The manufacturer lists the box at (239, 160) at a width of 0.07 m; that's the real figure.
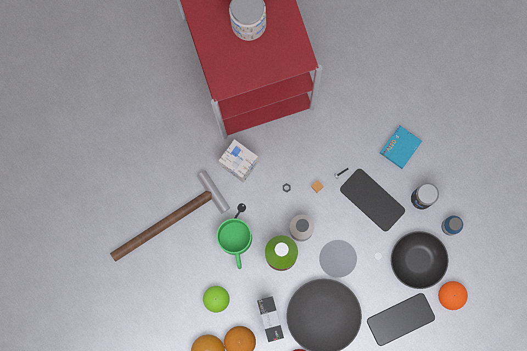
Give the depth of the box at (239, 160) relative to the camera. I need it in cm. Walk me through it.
True size = 7.0 cm (as stated)
Opposite edges: (225, 151), (252, 170)
Size in the image = sqrt((252 - 225)^2 + (170 - 151)^2) = 33 px
Focal length ≈ 1310 px
Distance = focal length * true size / size in the image = 1310 * 7.0 / 33 = 277.9 cm
